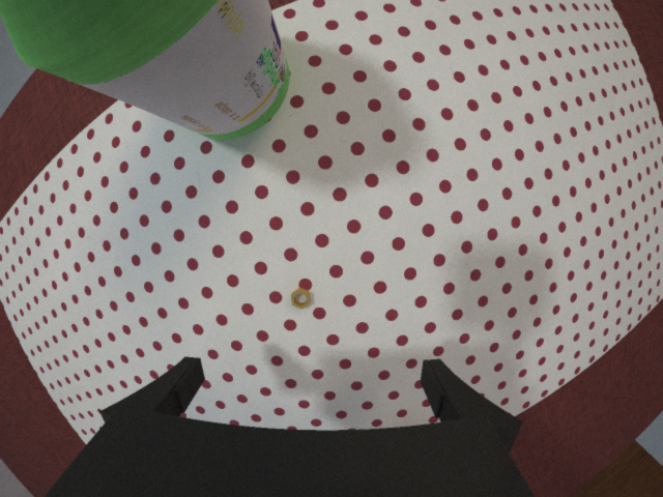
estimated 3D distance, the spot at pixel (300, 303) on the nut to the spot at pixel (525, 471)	0.288 metres
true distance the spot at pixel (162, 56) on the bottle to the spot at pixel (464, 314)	0.187 metres
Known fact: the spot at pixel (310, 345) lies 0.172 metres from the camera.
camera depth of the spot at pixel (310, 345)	0.172 metres
